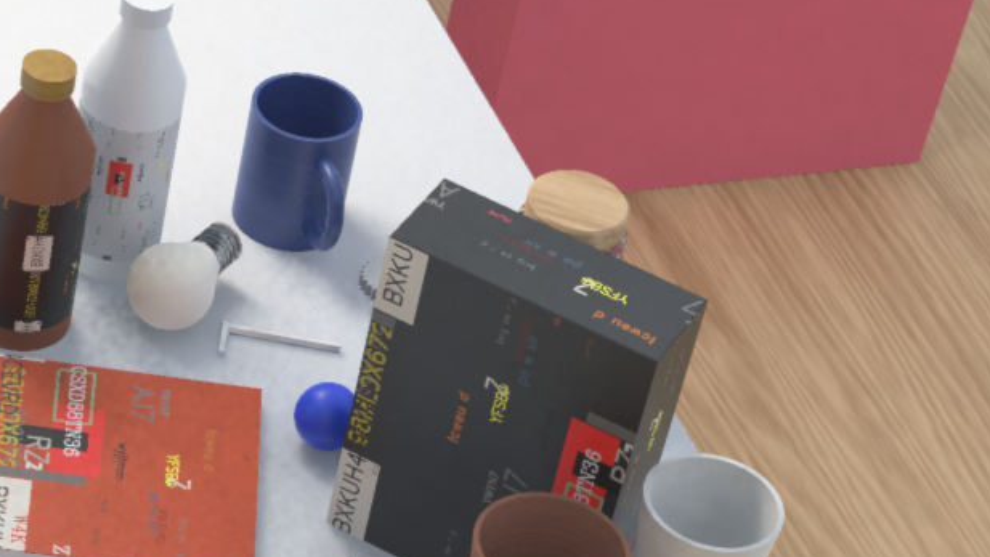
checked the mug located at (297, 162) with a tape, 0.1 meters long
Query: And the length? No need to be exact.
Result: 0.1 meters.
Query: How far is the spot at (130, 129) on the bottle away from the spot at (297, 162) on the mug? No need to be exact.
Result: Straight line: 0.1 meters.
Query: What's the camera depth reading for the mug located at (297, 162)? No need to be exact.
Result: 2.1 meters from the camera.
